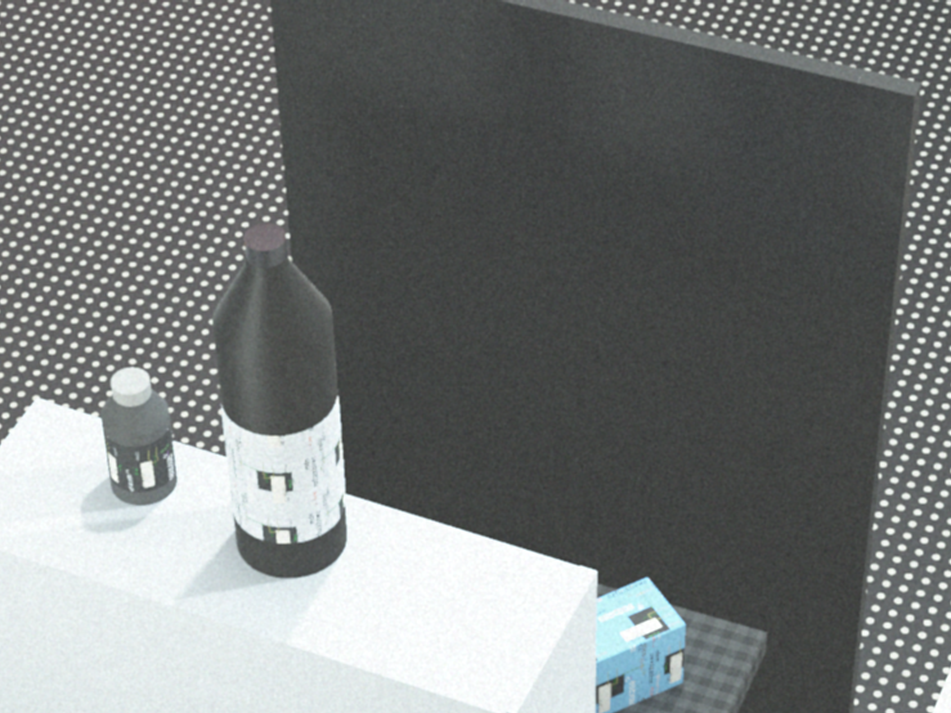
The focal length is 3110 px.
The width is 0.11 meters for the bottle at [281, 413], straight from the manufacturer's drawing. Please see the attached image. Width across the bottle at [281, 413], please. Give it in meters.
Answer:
0.11 meters
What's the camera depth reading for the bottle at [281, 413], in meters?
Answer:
2.93 meters
